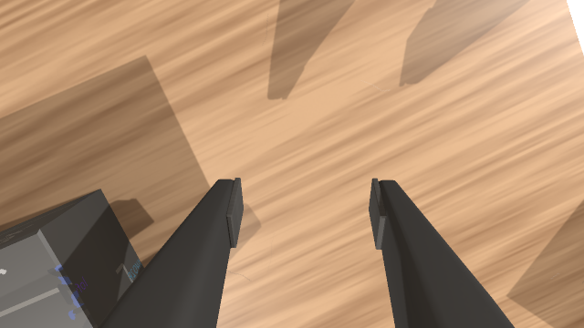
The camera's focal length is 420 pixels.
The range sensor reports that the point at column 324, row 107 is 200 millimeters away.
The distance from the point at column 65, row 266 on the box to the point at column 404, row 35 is 172 millimeters.
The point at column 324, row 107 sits 200 millimeters from the camera.
